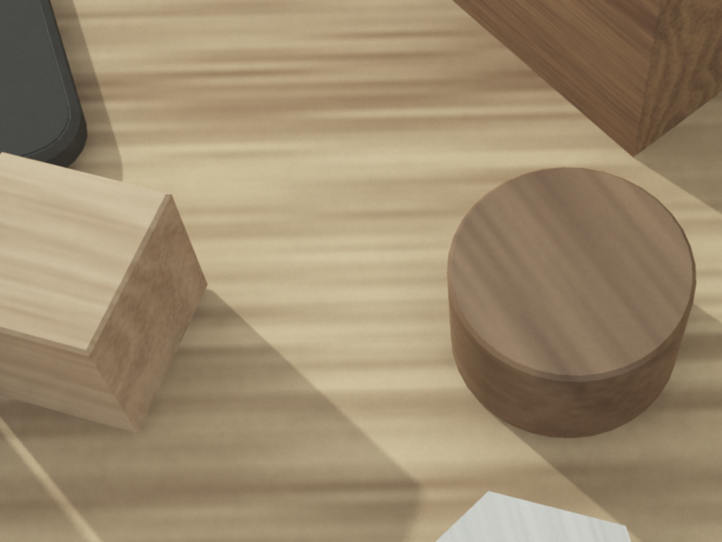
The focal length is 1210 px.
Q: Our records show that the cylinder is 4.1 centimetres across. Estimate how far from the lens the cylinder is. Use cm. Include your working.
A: True span ≈ 4.1 cm (as stated)
Edge pixels: (449, 302), (693, 302)
Span in pixels = 693 - 449 = 244 px
Distance = focal length * true span / span in pixels = 1210 * 4.1 / 244 = 20.3 cm
